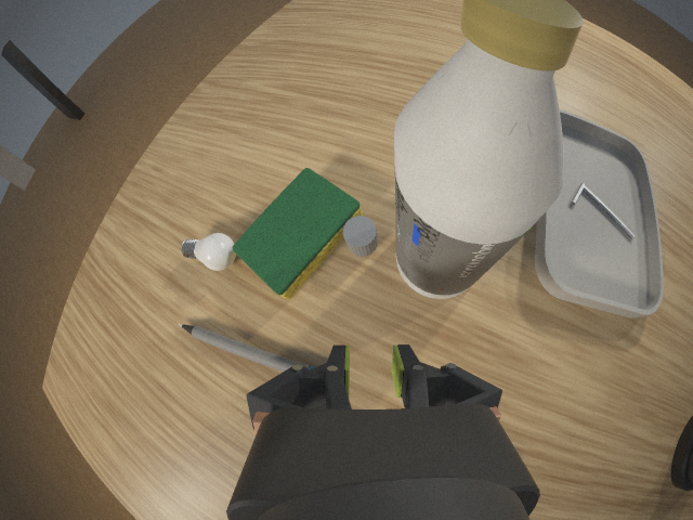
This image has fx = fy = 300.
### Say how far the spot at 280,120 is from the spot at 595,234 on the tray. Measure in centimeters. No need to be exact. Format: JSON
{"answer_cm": 33}

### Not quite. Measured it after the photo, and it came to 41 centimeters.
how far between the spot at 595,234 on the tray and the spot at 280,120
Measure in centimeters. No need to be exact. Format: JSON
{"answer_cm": 41}

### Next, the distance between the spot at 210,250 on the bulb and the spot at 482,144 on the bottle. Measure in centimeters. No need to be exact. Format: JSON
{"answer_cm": 26}

